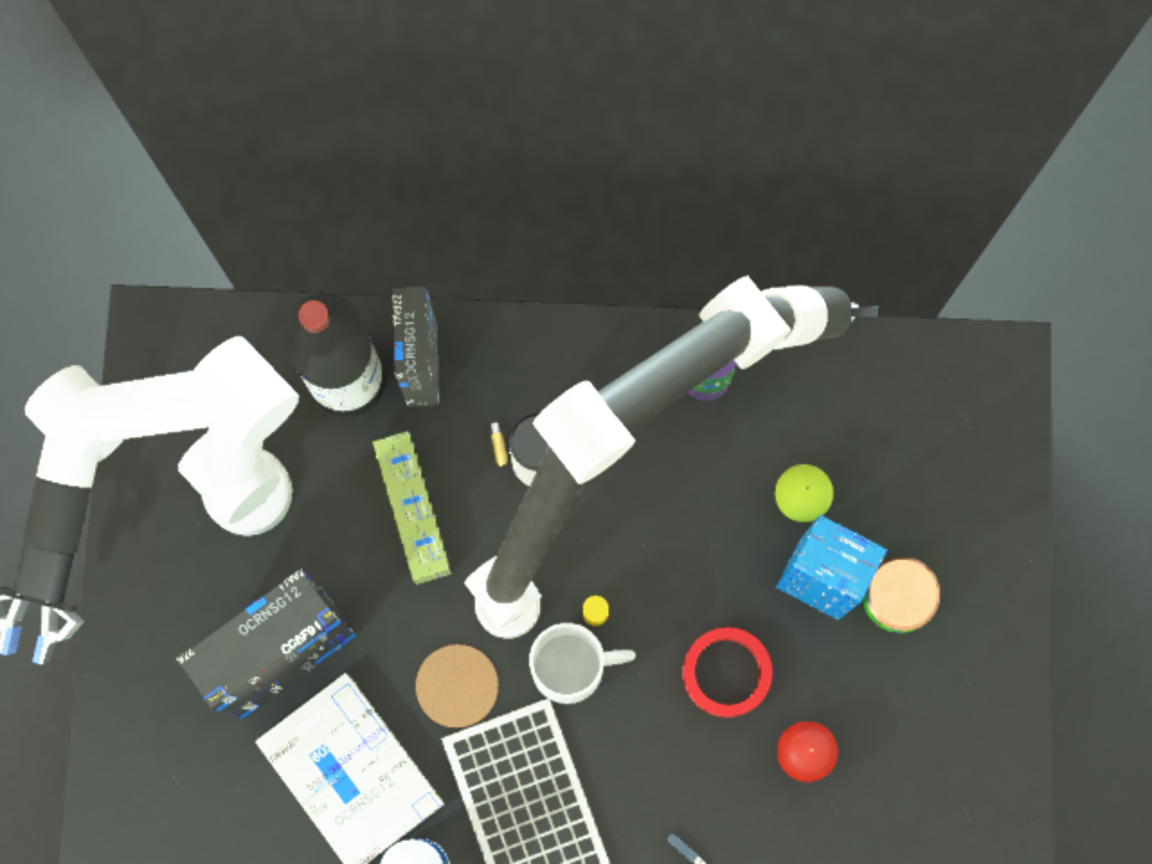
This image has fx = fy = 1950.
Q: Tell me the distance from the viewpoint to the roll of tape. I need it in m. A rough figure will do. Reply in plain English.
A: The camera is separated from the roll of tape by 2.2 m.
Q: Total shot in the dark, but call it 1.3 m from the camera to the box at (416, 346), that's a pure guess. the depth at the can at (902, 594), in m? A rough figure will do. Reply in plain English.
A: The can at (902, 594) has a depth from the camera of 2.2 m.
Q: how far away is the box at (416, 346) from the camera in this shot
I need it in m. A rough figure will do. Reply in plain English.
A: The distance from the camera to the box at (416, 346) is 2.1 m.
